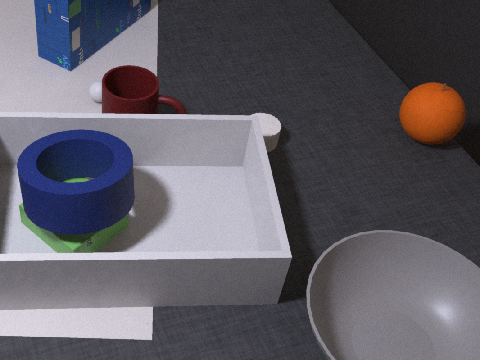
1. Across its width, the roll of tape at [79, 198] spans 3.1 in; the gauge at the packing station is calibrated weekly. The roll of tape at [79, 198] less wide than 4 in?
yes
